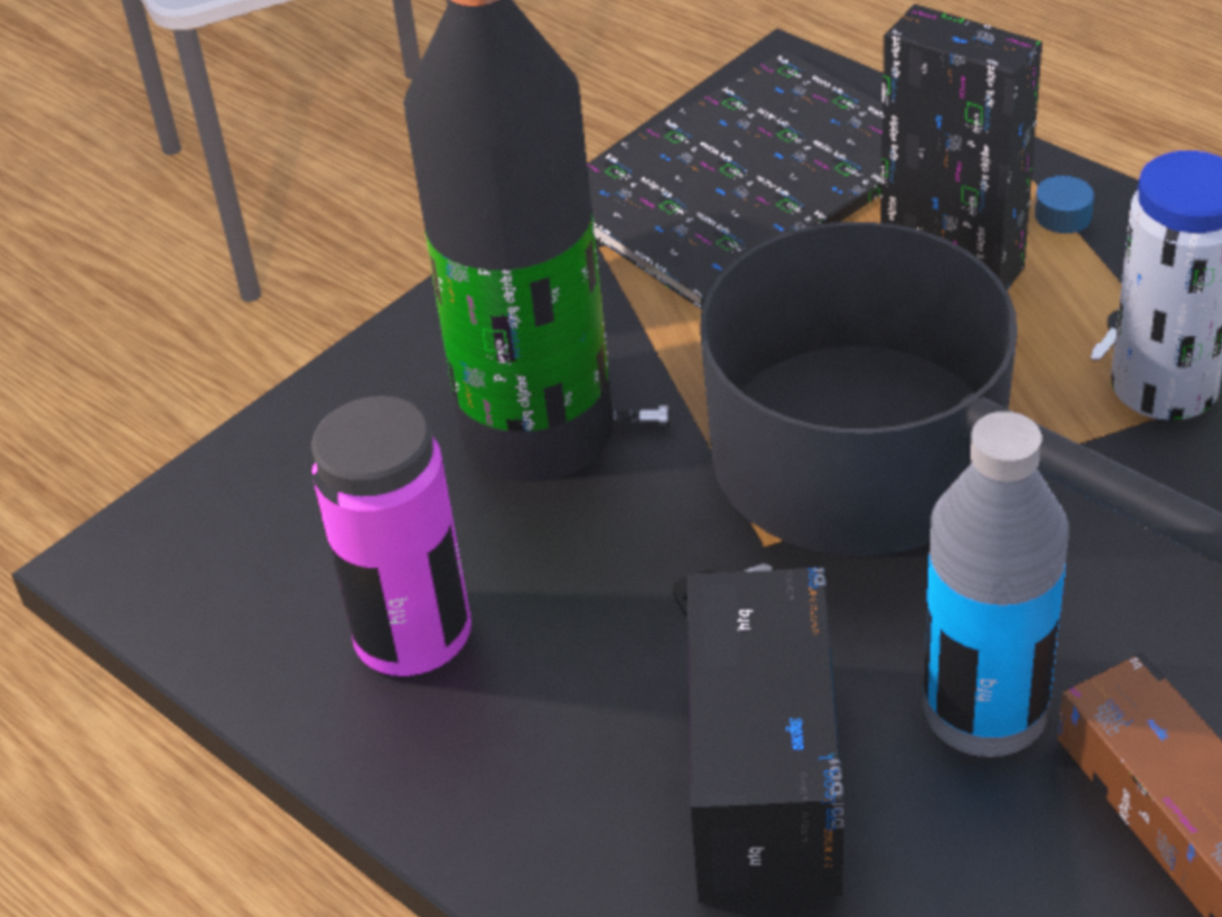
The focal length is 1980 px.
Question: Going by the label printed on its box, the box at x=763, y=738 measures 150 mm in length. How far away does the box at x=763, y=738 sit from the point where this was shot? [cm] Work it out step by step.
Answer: Actual span ~ 15.0 cm (as stated)
Edge pixels: (756, 572), (771, 898)
Span in the image = sqrt((771 - 756)**2 + (898 - 572)**2) = 326 px
Distance = focal length * actual span / span in the image = 1980 * 15.0 / 326 = 91.1 cm
